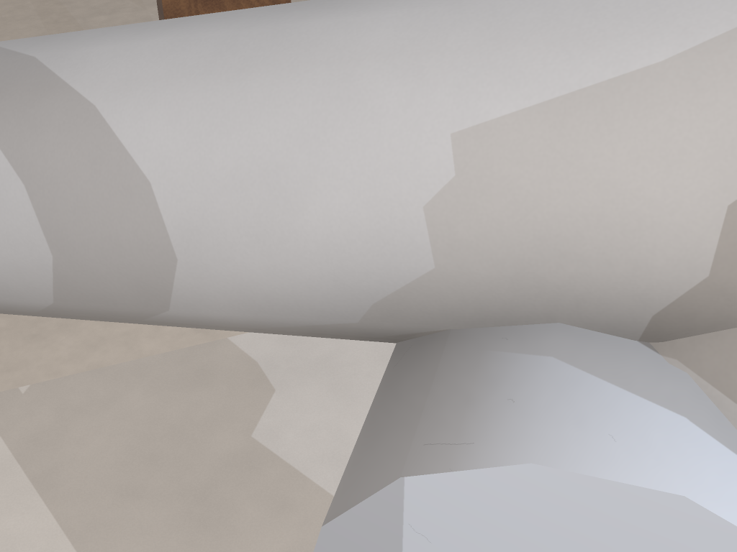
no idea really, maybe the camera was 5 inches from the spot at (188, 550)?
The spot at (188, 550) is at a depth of 15 inches.
